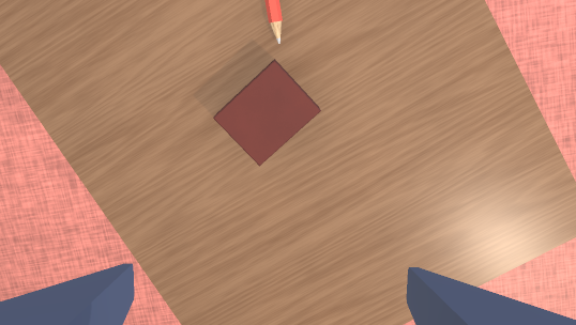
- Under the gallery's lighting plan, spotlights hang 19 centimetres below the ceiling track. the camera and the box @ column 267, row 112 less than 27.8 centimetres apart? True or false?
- False
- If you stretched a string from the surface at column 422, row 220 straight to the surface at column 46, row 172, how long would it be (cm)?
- 31.1 centimetres
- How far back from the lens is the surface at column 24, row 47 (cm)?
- 34.8 centimetres
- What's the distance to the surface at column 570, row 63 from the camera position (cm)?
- 36.2 centimetres
